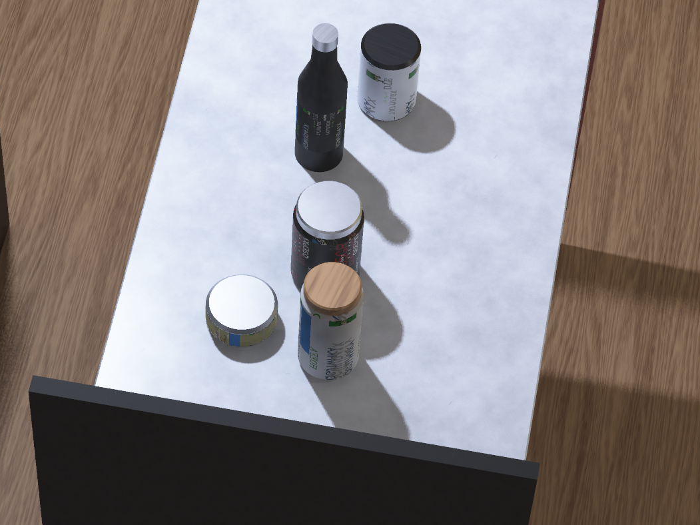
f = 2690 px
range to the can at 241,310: 314 cm
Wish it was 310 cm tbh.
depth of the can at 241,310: 314 cm
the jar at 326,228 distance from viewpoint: 310 cm
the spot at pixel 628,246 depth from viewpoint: 419 cm
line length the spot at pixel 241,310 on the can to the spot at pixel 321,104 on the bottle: 27 cm
